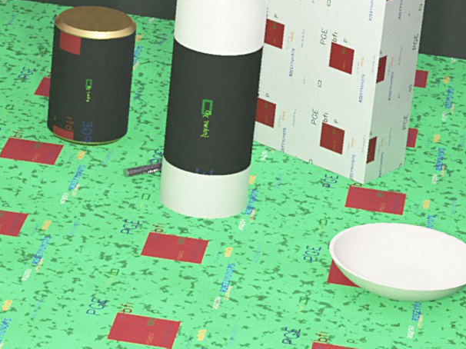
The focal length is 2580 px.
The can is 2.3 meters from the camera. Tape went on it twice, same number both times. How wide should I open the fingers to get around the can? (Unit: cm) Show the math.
Depth = 230.0 cm (from the question)
Endpoints: (50, 72), (132, 79)
Size in pixels = √((132 - 50)² + (79 - 72)²) = 82 px
Physical size = depth · size in pixels / focal length = 230.0 · 82 / 2580 = 7.3 cm
